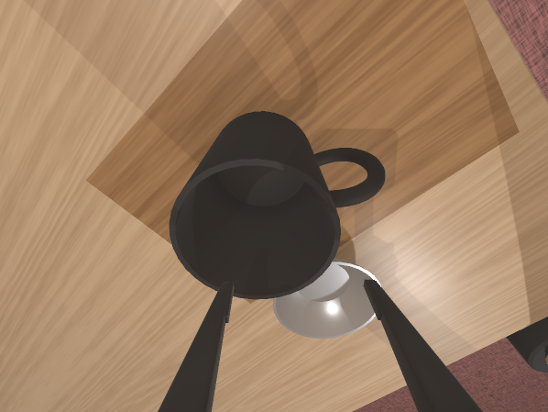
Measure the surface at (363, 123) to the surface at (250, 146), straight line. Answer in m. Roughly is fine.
about 0.12 metres
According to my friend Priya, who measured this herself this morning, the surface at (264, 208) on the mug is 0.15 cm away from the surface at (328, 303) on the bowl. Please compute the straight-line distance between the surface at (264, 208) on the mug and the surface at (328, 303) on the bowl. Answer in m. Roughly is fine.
I think there's been a mix-up: it looks like 0.15 metres, not 0.15 cm.
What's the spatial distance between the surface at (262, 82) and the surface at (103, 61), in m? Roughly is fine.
about 0.12 metres
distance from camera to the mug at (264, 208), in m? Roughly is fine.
about 0.24 metres
